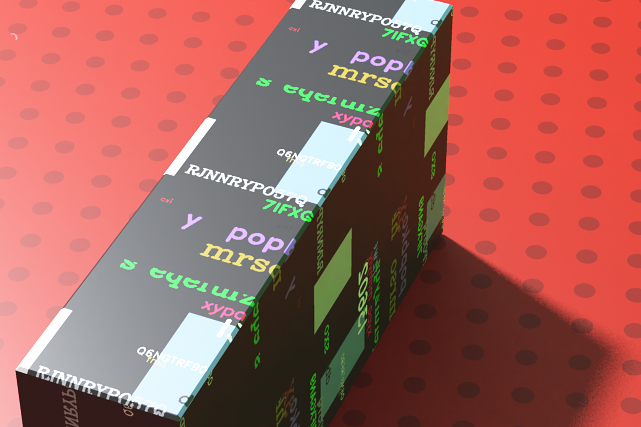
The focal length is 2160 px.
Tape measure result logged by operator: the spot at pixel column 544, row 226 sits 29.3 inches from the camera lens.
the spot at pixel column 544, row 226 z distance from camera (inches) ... 29.3
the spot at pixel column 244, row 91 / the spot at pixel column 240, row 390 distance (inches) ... 4.1
